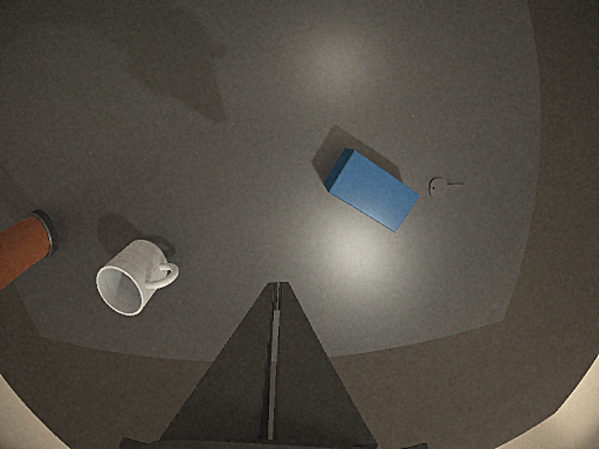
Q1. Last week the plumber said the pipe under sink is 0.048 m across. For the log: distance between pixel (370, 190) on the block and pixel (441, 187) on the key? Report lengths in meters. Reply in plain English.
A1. Pixel (370, 190) on the block and pixel (441, 187) on the key are 0.129 m apart.

